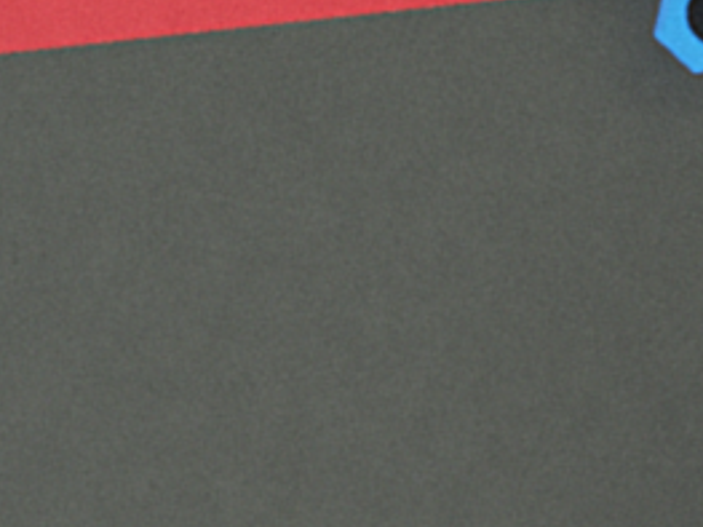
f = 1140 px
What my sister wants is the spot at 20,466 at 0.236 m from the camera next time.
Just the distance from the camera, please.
0.203 m.
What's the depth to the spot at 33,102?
0.196 m.
